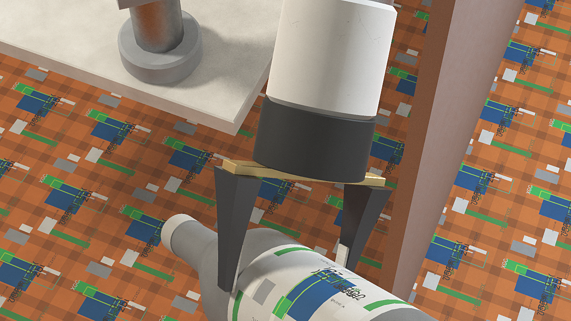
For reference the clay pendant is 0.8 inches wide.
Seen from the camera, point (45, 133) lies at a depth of 76.6 inches.
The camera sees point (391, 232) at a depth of 44.7 inches.
